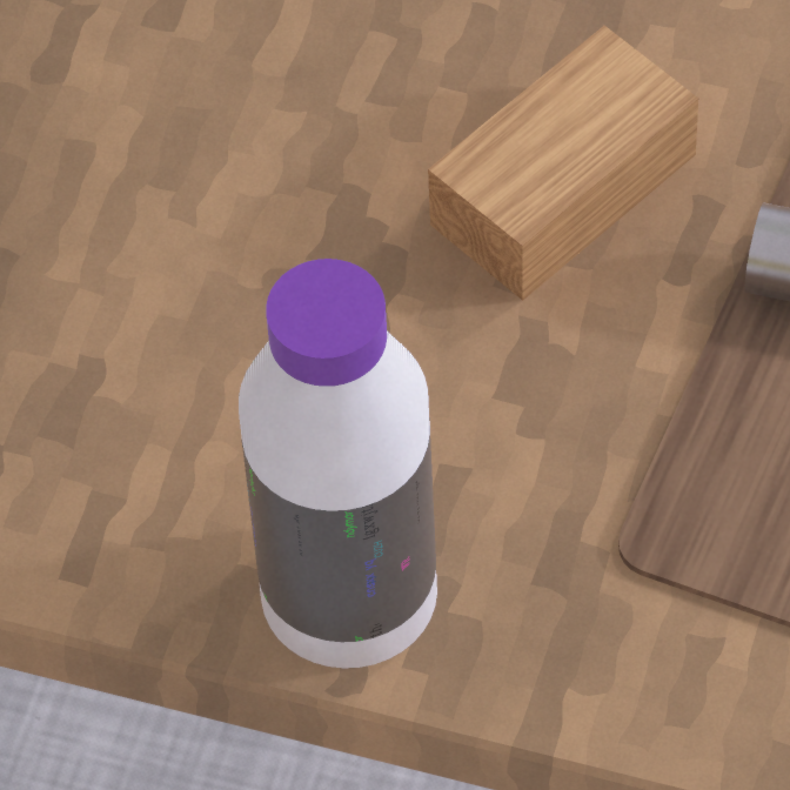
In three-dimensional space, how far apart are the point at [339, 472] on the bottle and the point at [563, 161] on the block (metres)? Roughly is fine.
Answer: 0.18 meters.
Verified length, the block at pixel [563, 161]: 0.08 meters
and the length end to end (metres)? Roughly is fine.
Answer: 0.08 meters.
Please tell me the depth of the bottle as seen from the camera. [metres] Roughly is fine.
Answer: 1.04 meters.
